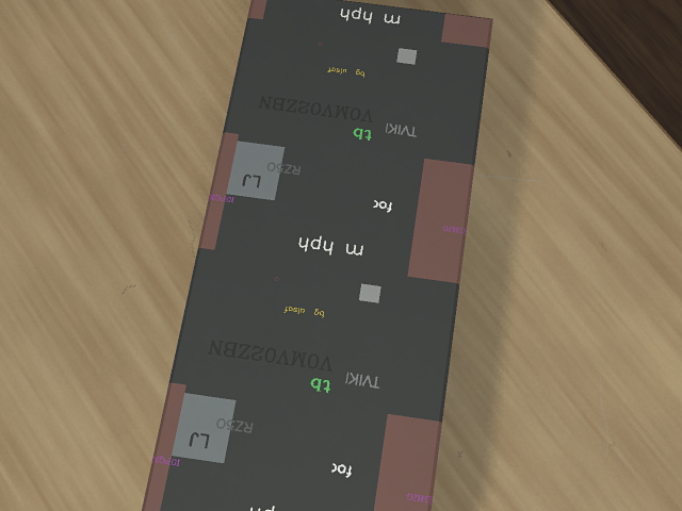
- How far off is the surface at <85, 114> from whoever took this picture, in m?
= 0.443
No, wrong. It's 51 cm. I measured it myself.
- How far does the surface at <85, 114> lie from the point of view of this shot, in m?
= 0.51
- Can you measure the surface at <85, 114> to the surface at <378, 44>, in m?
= 0.159
